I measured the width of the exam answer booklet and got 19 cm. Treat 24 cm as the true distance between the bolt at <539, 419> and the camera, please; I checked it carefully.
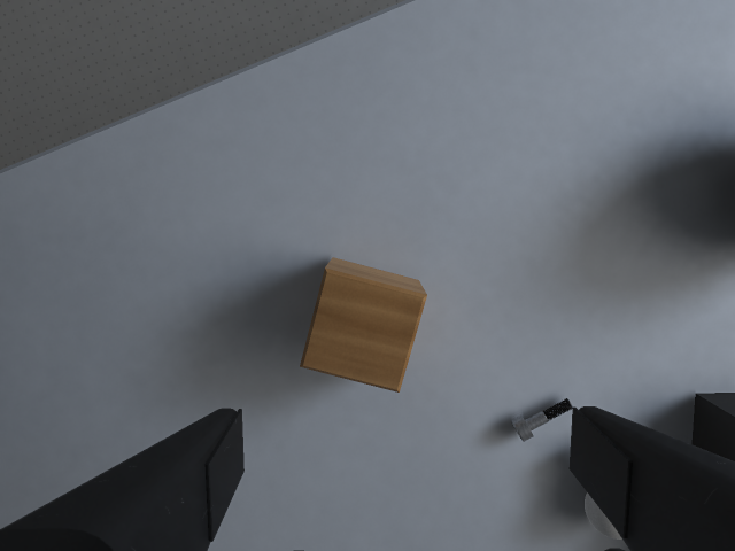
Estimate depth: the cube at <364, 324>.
20 cm

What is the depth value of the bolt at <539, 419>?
24 cm

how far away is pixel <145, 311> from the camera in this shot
24 cm

